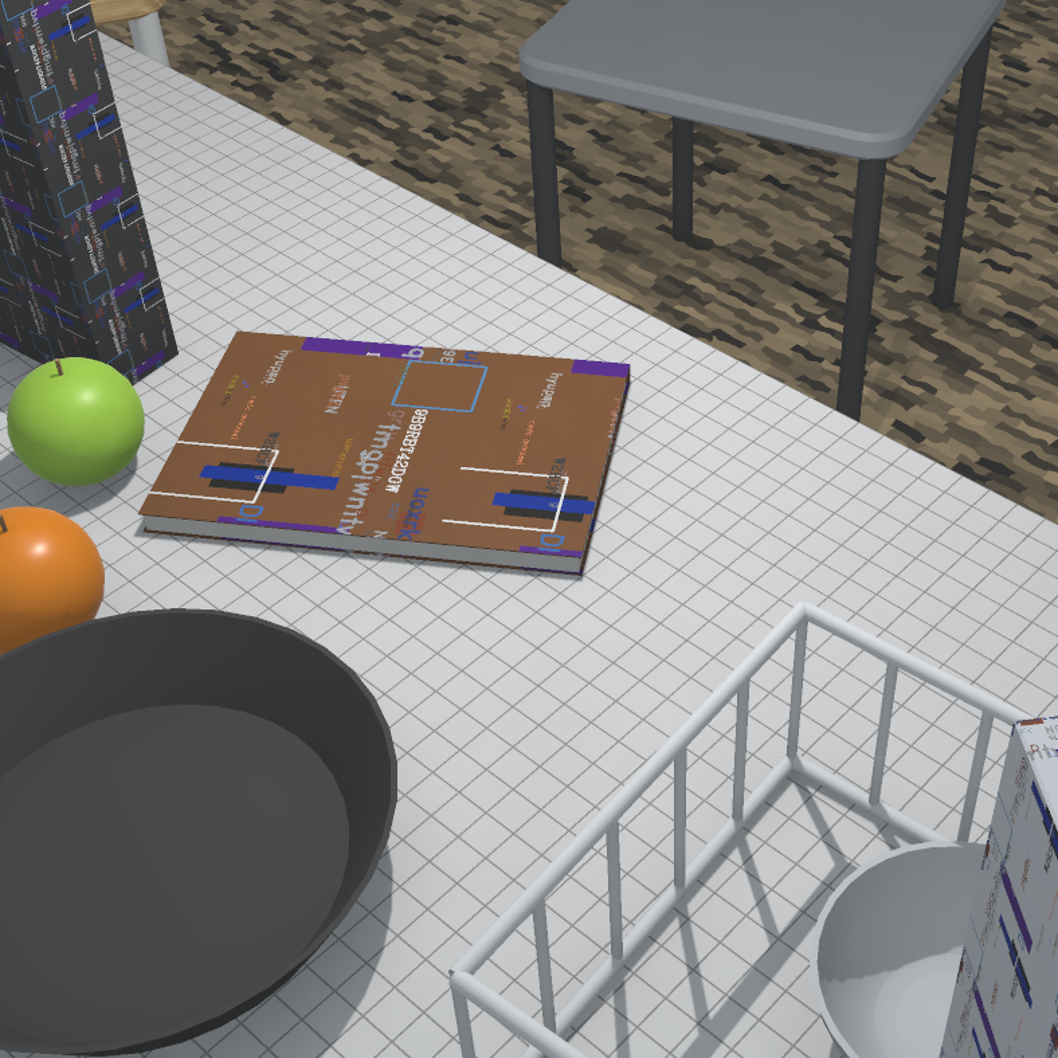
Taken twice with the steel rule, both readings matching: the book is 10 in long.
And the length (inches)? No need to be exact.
10 in.
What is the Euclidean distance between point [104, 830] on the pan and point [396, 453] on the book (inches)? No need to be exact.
Approx. 11 in.
